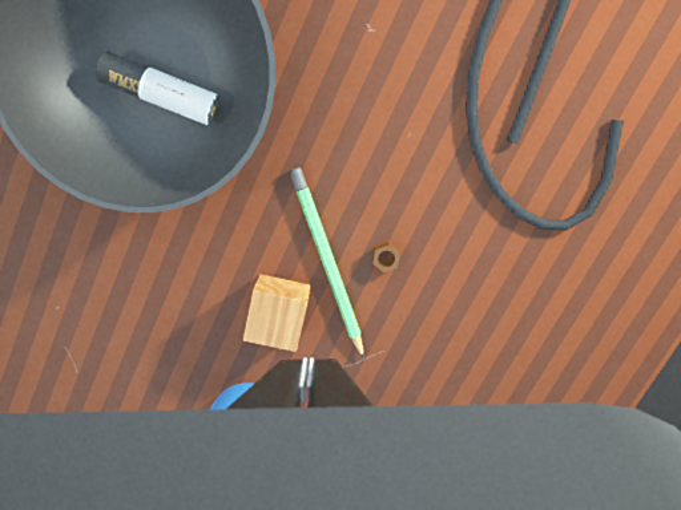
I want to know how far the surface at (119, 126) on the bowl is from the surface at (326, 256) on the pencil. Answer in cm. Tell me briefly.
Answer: Just about 14.7 cm.
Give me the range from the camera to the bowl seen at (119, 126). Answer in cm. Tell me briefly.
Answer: 32.2 cm, roughly.
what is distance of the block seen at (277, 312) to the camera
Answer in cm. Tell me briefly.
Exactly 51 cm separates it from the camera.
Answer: Based on your figure, 51 cm.
